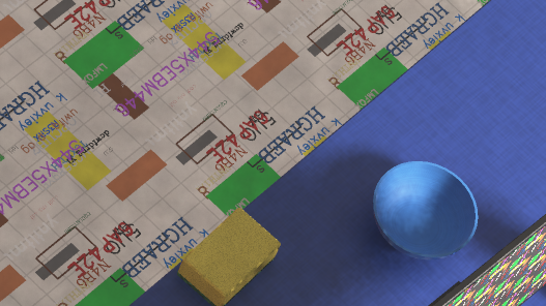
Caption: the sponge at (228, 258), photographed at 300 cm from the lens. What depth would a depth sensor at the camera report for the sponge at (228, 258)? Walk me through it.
Depth ≈ 300.0 cm (from the question)
No estimate is needed, so the answer is 300.0 cm.
